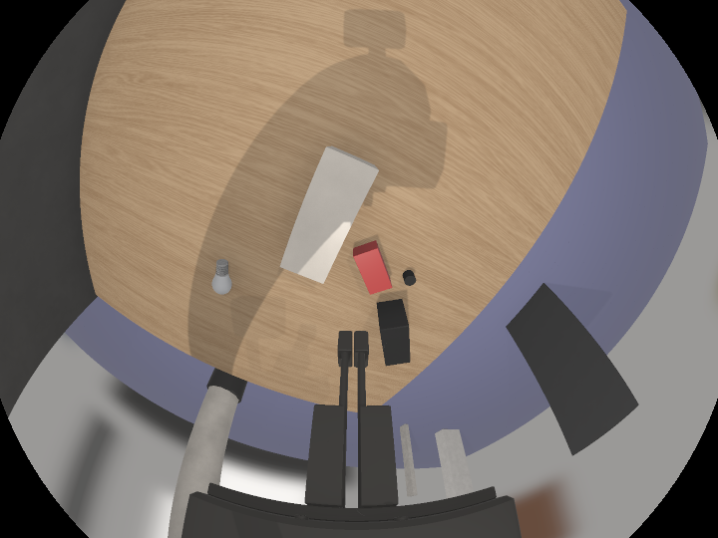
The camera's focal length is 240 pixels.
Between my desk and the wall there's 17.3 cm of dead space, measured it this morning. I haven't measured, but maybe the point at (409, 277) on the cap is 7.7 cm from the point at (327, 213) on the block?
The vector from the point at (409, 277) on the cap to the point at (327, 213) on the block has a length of 13.1 cm.
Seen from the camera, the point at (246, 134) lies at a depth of 20.5 cm.
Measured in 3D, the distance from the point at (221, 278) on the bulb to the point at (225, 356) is 21 cm.
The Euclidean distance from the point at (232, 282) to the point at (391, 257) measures 21.8 cm.
